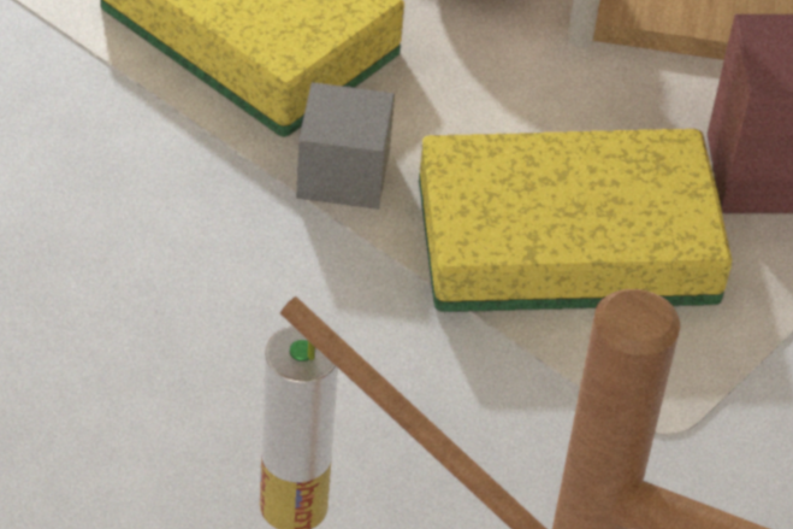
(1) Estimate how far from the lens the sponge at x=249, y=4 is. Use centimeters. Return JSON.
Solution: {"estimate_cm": 101.1}
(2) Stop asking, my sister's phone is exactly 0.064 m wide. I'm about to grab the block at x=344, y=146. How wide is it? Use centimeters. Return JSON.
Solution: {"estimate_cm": 3.5}
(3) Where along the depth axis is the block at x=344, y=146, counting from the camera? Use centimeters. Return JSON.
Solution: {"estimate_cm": 95.5}
